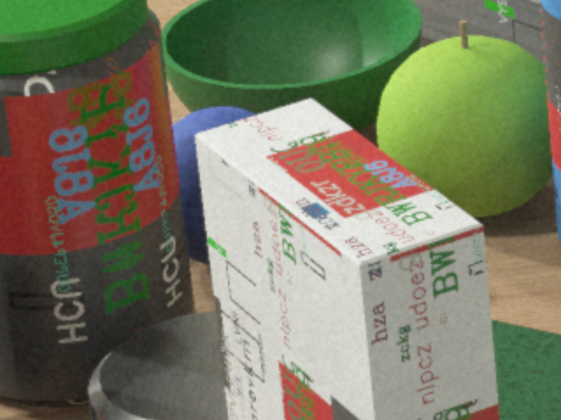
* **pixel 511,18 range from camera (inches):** 62.7
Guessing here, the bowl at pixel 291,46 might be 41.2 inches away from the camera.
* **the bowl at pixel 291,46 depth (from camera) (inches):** 63.7
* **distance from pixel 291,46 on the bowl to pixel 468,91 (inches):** 6.3
